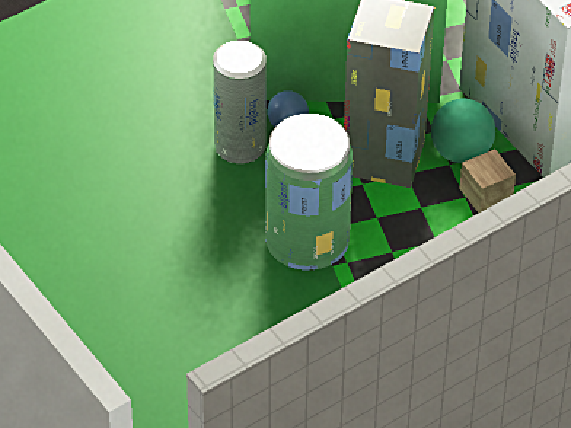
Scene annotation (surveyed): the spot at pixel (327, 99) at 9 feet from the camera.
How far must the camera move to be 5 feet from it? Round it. 4 feet
